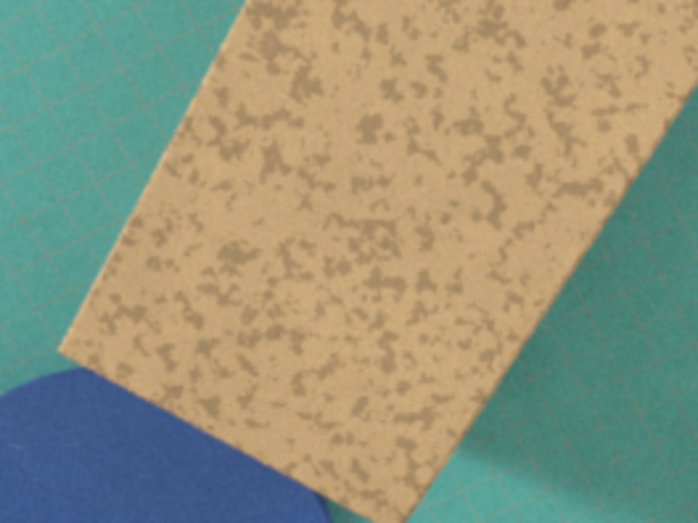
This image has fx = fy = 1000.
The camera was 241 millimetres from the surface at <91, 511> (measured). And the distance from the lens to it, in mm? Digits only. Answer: 241
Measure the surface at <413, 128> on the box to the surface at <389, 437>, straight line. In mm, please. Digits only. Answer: 56
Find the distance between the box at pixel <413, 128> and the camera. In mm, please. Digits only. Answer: 166
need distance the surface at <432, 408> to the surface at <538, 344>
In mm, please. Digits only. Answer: 48
